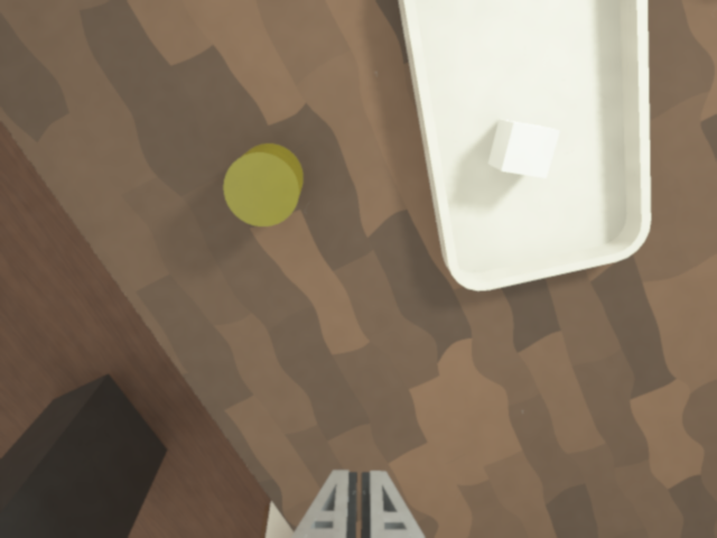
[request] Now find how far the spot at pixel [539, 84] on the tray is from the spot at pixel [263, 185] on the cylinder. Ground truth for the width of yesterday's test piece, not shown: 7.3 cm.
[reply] About 19.6 cm apart.
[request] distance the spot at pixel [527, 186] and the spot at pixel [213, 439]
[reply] Just about 128.4 cm.
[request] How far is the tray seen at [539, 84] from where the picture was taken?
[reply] The depth is 33.8 cm.
